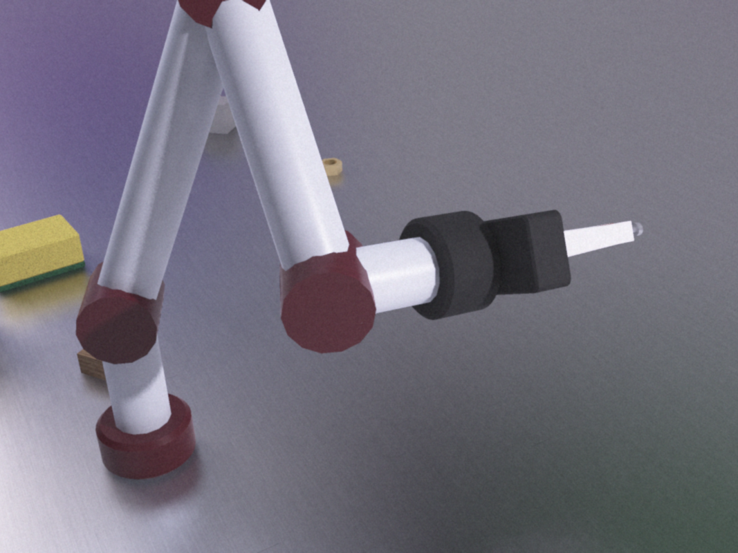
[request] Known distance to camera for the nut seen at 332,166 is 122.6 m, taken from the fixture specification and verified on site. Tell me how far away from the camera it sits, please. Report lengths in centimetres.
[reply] 122.6 m can't be right. It looks like about 122.6 cm.
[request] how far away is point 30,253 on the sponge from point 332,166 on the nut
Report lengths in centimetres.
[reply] 39.5 cm
